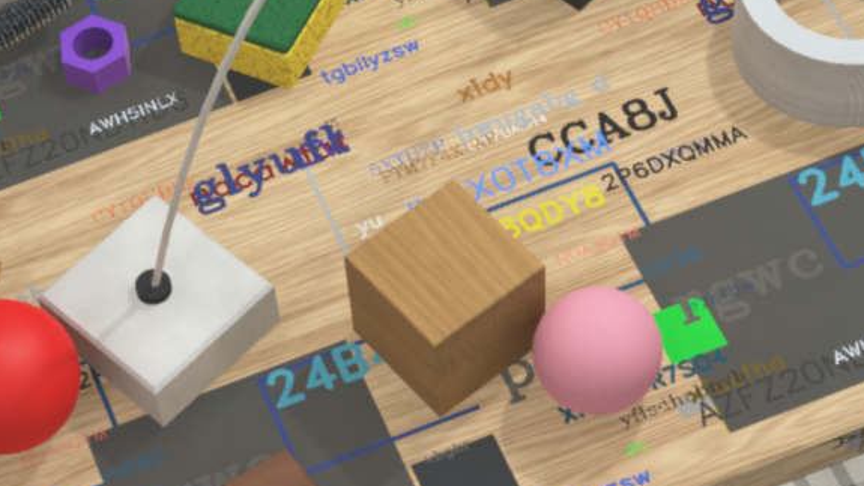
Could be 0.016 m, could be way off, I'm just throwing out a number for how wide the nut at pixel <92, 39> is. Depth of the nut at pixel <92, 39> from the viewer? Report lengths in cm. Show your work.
Real size ≈ 3.3 cm
Endpoints: (62, 54), (128, 54)
Size in pixels = 128 - 62 = 66 px
Focal length ≈ 2470 px
Distance from the camera = focal length · real size / size in pixels = 2470 · 3.3 / 66 = 123.5 cm
